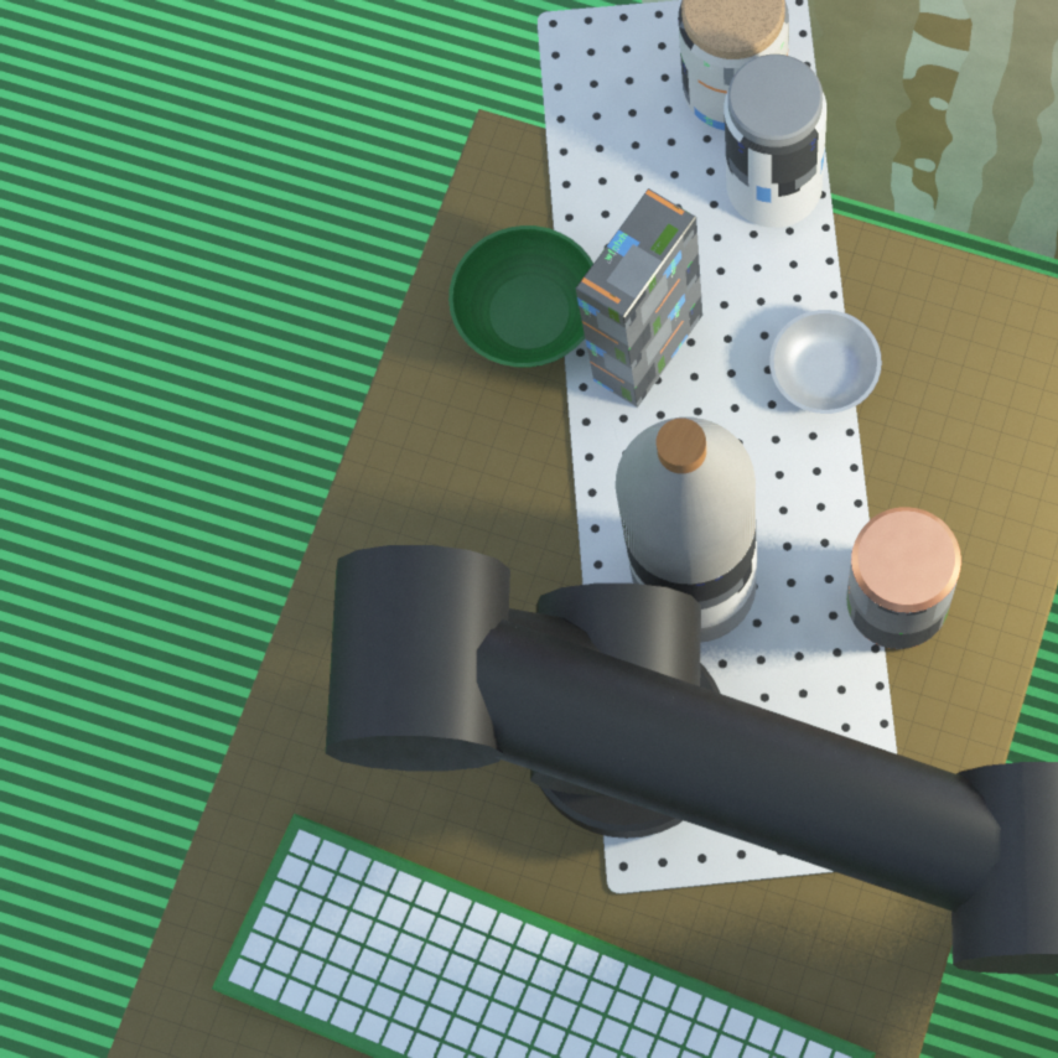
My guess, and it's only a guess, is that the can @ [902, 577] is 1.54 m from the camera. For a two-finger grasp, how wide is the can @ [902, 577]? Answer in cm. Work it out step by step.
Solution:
Distance from the camera ≈ 160.5 cm
Edges: (849, 565), (953, 591)
Size in pixels = √((953 - 849)² + (591 - 565)²) = 107 px
Focal length ≈ 2380 px
Actual size = distance from the camera · size in pixels / focal length = 160.5 · 107 / 2380 = 7.2 cm
